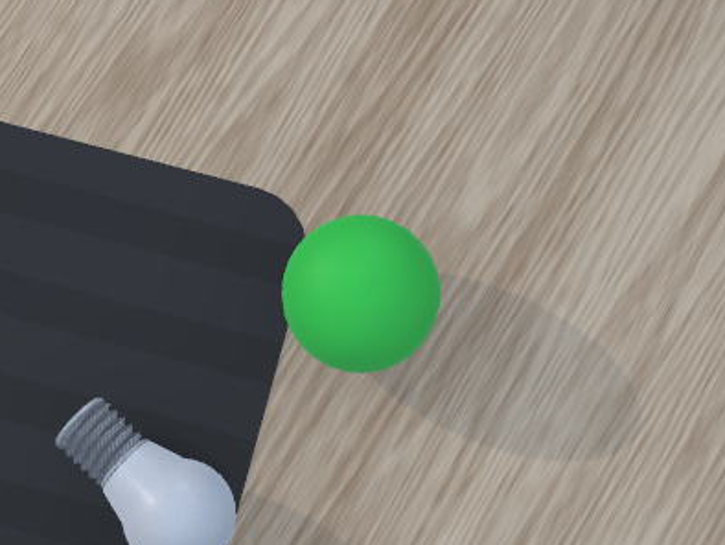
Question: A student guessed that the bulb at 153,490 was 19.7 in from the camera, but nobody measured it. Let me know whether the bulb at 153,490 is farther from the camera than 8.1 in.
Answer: yes

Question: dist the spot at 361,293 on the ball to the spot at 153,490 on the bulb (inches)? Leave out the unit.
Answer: 2.7

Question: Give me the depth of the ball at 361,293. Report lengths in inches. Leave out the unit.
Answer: 12.3

